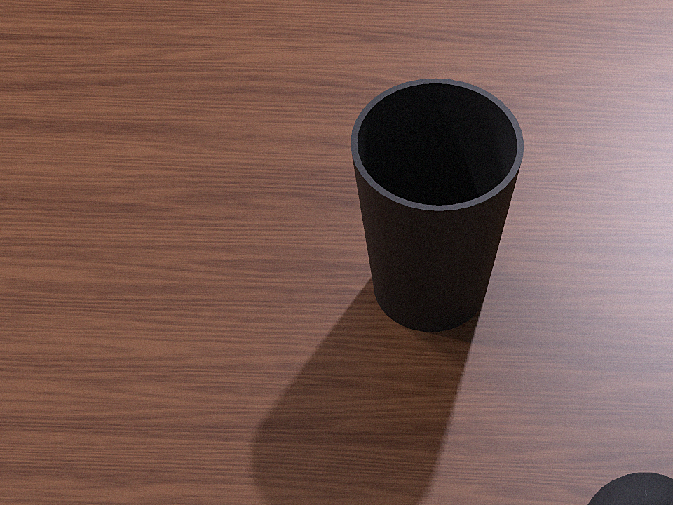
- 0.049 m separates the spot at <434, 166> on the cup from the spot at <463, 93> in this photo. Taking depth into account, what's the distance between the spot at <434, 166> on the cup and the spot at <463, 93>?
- 0.049 m
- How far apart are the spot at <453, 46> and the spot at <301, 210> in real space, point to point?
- 0.133 m
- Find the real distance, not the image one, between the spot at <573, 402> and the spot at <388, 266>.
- 0.107 m
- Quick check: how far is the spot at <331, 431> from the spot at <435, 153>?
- 0.137 m
